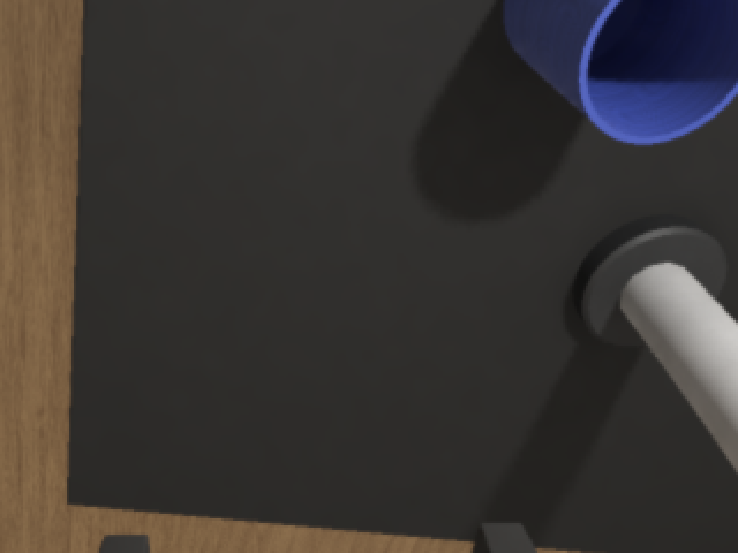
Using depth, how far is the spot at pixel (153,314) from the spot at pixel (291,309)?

9 centimeters.

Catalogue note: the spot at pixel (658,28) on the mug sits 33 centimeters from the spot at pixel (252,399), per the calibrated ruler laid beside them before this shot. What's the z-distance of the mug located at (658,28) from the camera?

41 centimeters.

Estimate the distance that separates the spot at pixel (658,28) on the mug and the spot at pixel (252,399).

33 centimeters.

